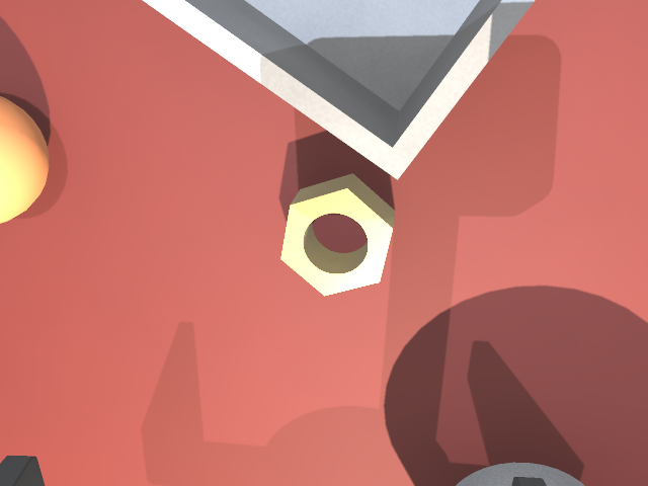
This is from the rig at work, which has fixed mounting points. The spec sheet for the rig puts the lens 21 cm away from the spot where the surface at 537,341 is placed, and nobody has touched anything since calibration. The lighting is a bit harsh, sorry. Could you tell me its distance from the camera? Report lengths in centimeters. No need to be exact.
21 cm
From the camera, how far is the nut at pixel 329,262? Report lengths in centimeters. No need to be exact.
20 cm
